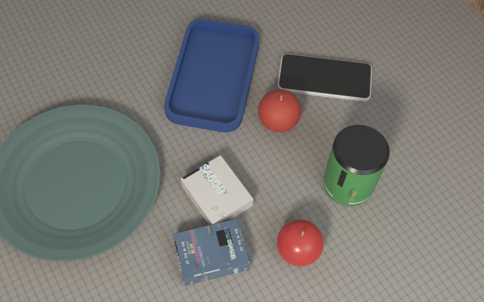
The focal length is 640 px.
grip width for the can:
71 millimeters.
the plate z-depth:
915 millimeters.
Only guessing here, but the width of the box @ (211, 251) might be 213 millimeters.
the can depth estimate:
815 millimeters.
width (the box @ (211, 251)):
89 millimeters.
